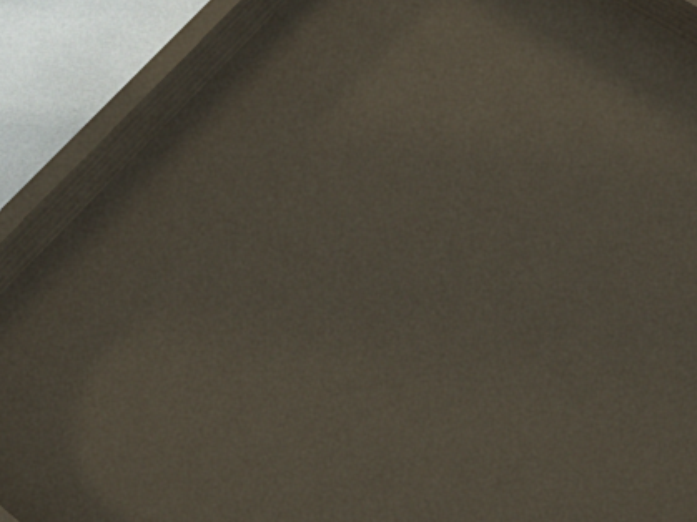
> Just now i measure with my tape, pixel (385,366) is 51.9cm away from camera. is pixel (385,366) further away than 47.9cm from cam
yes
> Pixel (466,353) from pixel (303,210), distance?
I get 7.9cm.
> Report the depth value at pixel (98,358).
It's 53.1cm away.
